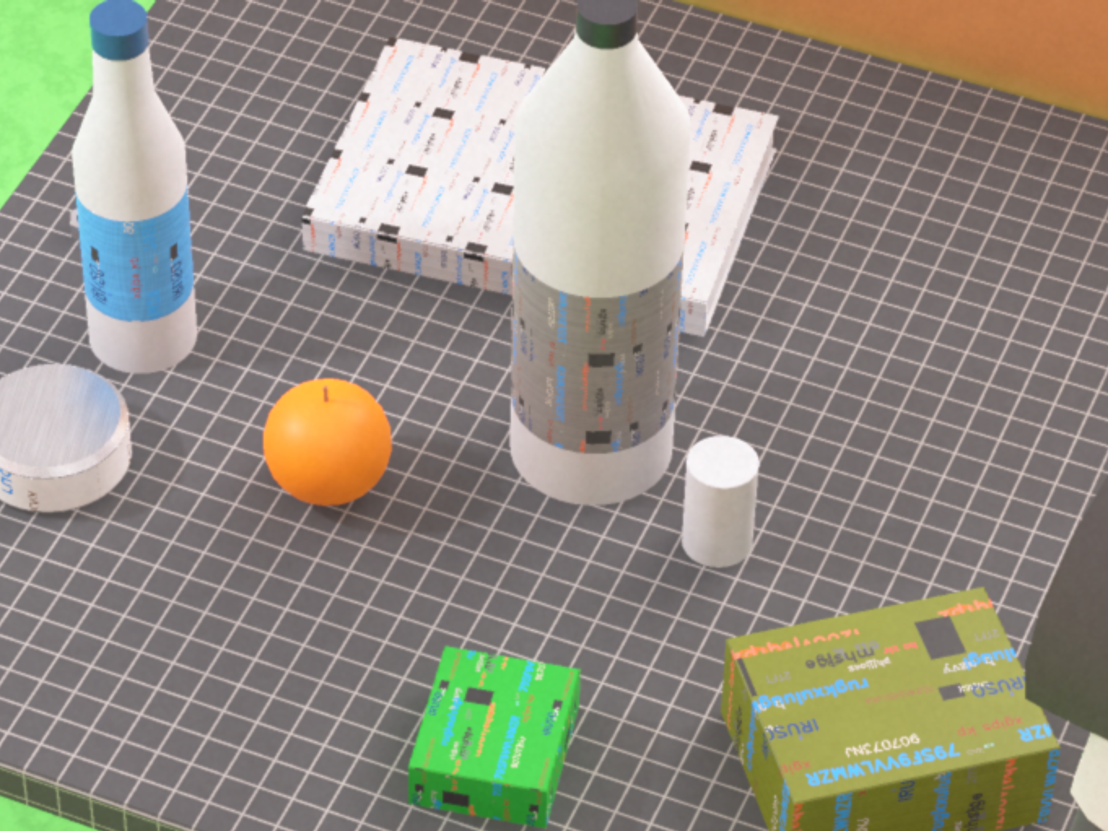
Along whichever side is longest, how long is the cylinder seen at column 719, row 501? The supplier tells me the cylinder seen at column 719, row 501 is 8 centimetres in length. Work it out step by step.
Physical size ≈ 8.0 cm, as given
No estimate is needed, so the answer is 8.0 cm.
